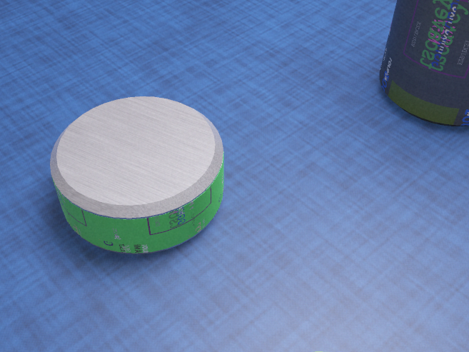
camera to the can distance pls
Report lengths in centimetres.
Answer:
26.9 centimetres.
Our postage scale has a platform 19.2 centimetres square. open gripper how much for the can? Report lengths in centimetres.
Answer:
8.1 centimetres.
